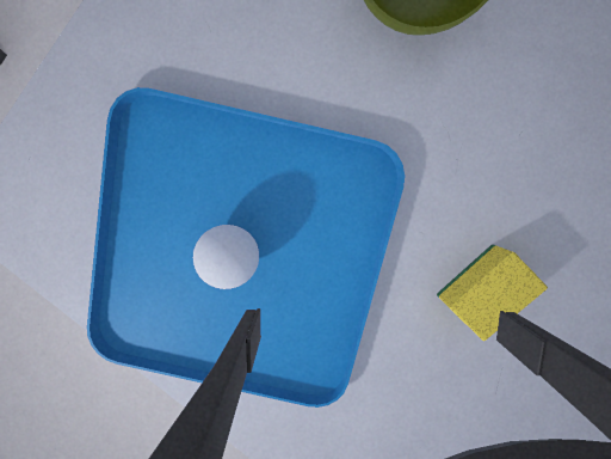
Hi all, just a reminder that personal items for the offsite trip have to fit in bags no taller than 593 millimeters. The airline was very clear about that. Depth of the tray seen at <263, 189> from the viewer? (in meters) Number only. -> 0.334
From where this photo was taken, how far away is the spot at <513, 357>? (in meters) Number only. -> 0.364
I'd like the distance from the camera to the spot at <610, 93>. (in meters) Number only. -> 0.309
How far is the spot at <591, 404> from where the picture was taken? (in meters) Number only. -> 0.087
